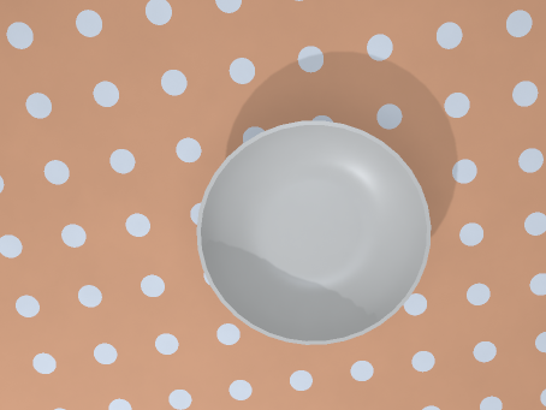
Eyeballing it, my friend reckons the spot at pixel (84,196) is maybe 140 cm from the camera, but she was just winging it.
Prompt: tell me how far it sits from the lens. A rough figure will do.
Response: Relative to the camera, the spot at pixel (84,196) sits at a depth of 45 cm.

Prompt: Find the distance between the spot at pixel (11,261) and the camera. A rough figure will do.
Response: The distance from the camera to the spot at pixel (11,261) is 46 cm.

